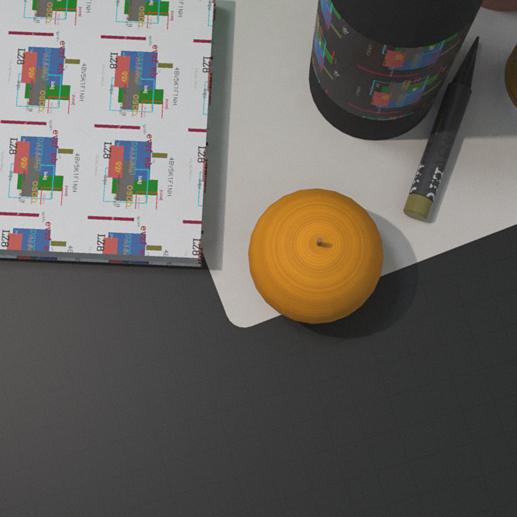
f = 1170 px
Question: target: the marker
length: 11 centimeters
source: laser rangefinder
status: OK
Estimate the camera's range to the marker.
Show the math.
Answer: True size = 11.0 cm (given)
Edges: (413, 218), (478, 36)
Apparent size = sqrt((478 - 413)**2 + (218 - 36)**2) = 193 px
Depth = focal length * true size / apparent size = 1170 * 11.0 / 193 = 66.7 cm
